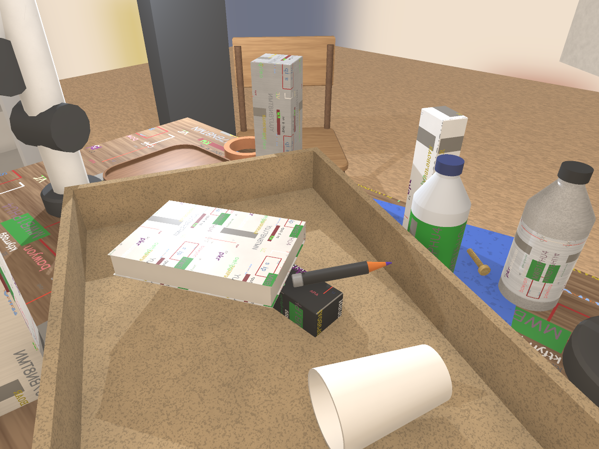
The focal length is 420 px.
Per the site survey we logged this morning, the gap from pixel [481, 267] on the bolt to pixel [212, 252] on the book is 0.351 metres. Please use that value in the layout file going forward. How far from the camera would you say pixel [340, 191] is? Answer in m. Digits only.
0.659

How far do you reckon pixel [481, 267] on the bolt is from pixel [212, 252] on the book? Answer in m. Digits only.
0.351

